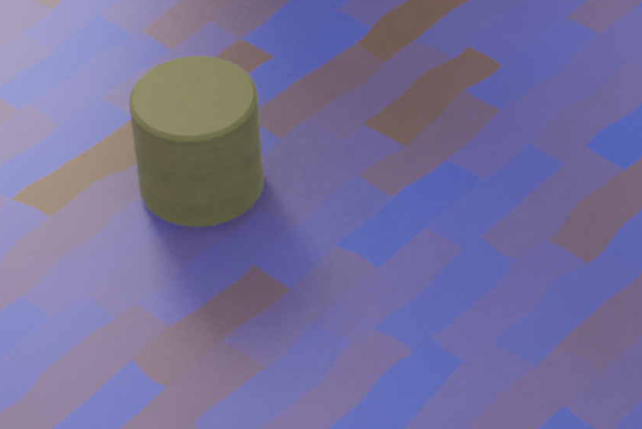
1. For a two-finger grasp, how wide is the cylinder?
2.7 cm
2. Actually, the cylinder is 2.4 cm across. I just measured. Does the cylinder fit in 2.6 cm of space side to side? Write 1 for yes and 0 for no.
1
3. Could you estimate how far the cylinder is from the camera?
42.7 cm
